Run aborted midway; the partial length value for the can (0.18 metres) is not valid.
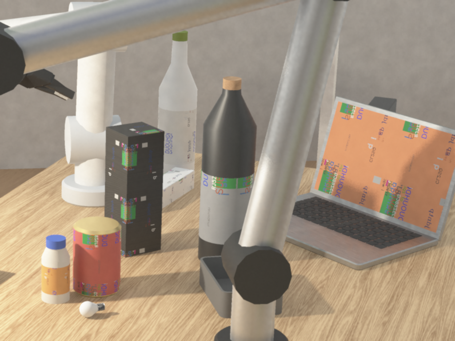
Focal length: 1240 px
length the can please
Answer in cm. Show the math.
Depth ≈ 191.3 cm
Opposite edges: (96, 297), (97, 216)
Size in the image = √((97 − 96)² + (297 − 216)²) = 81 px
Physical size = depth × size in the image / focal length = 191.3 × 81 / 1240 = 12.5 cm
